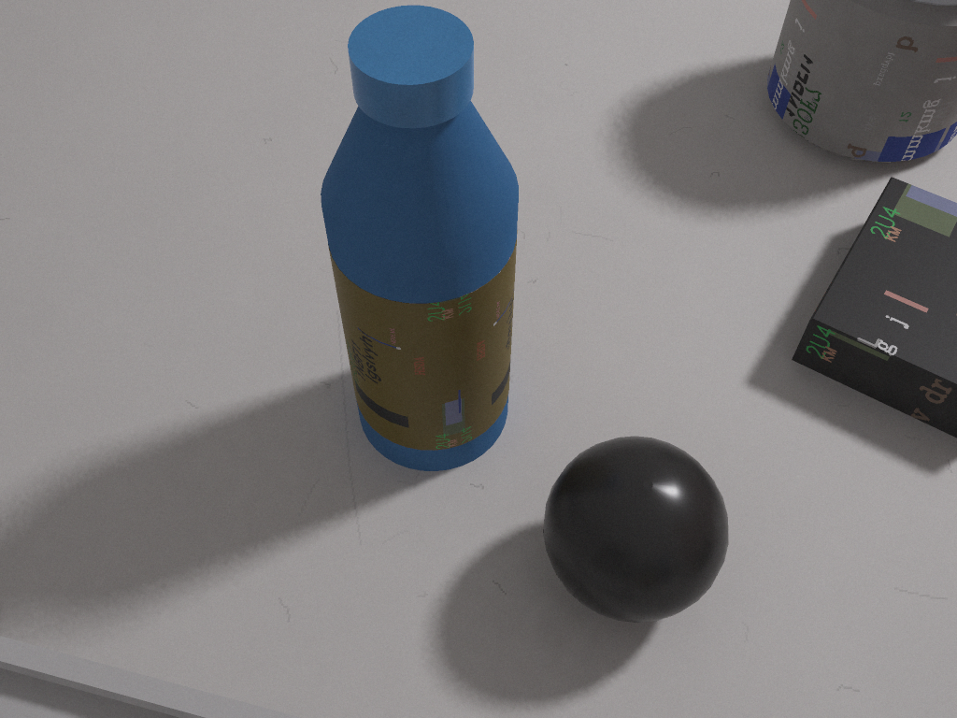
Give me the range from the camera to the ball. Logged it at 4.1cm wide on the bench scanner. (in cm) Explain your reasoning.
Physical size = 4.1 cm (from the question)
Endpoints: (556, 573), (715, 485)
Size in the image = √((715 − 556)² + (573 − 485)²) = 182 px
Focal length ≈ 990 px
Distance = focal length × physical size / size in the image = 990 × 4.1 / 182 = 22.3 cm
